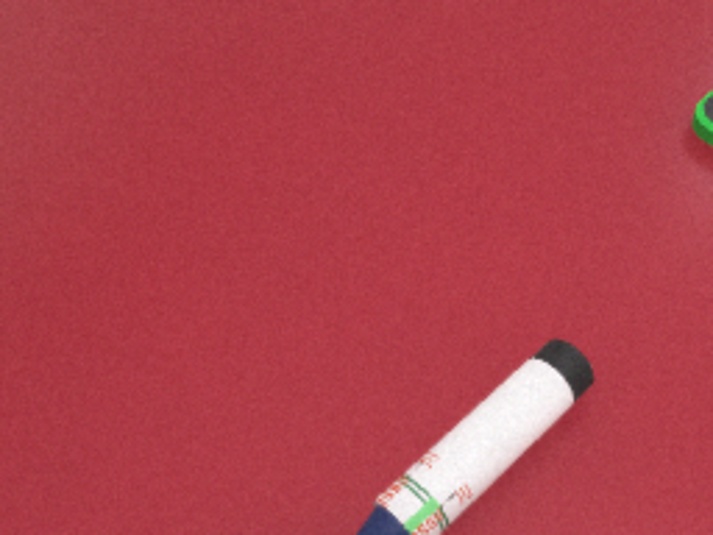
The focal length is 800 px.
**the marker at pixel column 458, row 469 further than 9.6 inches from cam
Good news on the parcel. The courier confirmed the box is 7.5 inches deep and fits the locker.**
no

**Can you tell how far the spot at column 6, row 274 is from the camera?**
Roughly 10 inches.

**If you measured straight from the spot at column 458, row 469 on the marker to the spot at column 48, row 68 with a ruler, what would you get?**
Around 8.4 inches, point to point.

